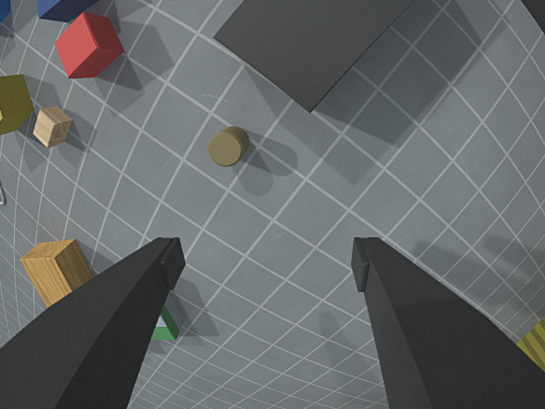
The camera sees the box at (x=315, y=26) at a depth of 0.106m.
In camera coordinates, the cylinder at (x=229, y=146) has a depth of 0.151m.
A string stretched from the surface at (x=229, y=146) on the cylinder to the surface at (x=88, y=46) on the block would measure 0.108m.
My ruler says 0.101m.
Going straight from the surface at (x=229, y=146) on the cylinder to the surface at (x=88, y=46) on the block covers 0.101m.
